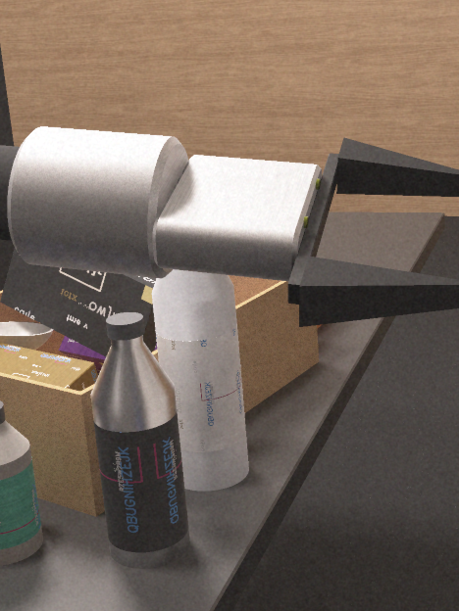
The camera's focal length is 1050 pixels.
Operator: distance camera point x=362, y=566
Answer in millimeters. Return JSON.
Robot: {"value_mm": 2054}
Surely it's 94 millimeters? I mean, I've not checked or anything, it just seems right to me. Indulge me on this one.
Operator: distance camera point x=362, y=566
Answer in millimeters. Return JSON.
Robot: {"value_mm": 2054}
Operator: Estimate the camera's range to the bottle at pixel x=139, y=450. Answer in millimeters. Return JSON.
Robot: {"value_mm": 840}
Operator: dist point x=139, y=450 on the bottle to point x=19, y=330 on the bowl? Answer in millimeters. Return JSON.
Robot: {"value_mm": 378}
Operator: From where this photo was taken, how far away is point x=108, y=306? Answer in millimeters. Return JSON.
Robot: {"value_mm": 1104}
